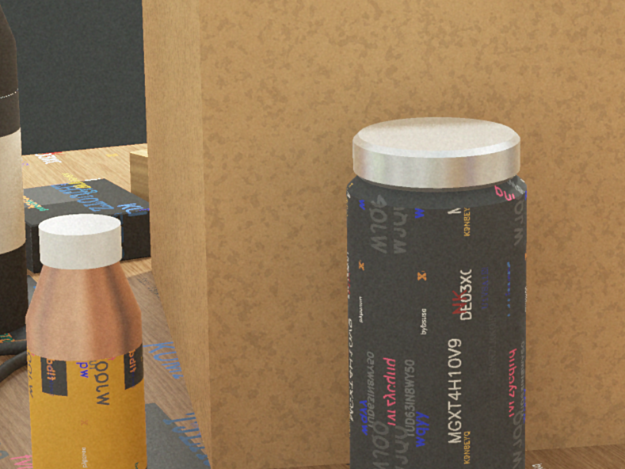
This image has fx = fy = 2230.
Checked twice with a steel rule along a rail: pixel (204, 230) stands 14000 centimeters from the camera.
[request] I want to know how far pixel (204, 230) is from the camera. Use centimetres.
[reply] 14000 centimeters can't be right. It looks like about 86.7 centimeters.
